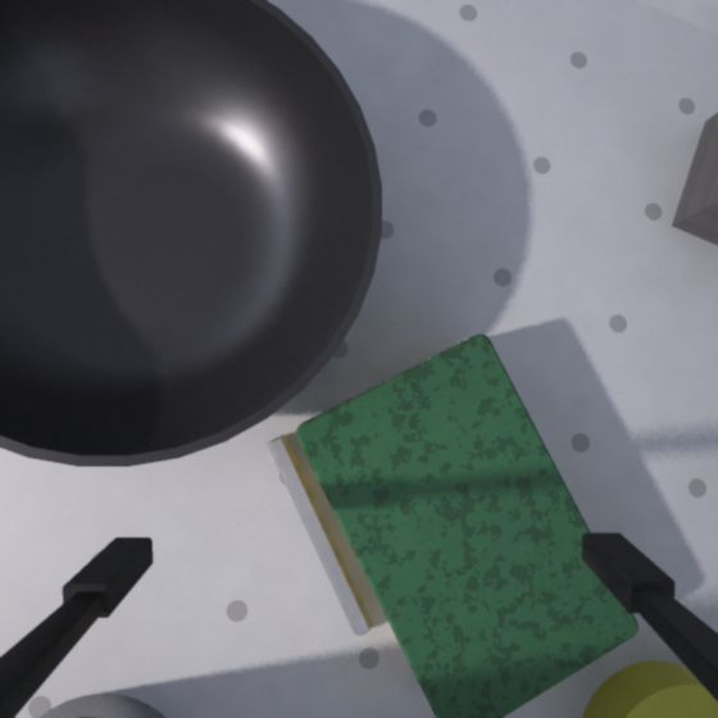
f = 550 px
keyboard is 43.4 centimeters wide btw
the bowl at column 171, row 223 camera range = 20.4 centimeters.
